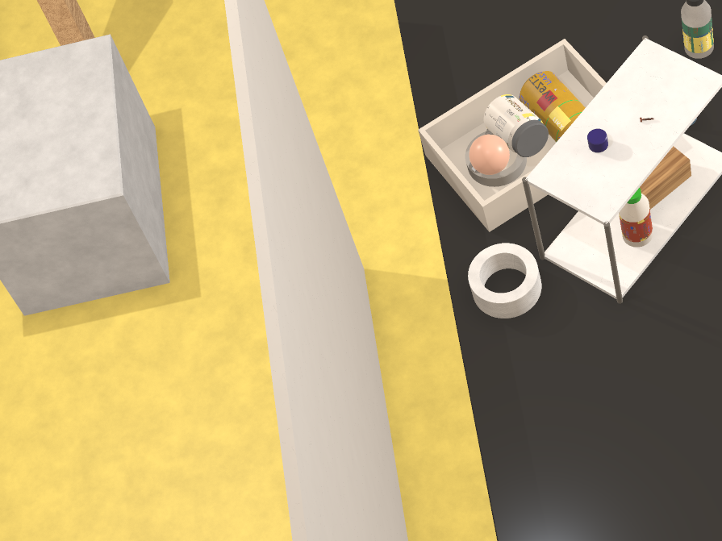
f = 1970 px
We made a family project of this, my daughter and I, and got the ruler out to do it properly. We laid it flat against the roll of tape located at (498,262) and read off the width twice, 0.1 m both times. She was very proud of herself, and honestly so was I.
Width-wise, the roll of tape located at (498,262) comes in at 0.1 m.
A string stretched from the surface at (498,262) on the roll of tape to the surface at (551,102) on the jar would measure 0.3 m.
